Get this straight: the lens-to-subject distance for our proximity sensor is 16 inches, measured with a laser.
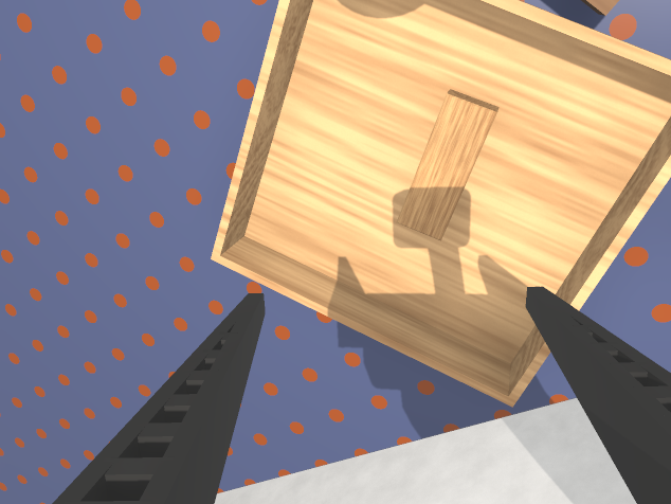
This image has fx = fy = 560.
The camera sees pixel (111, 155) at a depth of 14.6 inches.
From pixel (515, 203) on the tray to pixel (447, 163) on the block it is 1.8 inches.
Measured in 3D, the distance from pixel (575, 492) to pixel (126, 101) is 27.8 inches.
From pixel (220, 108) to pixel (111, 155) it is 3.6 inches.
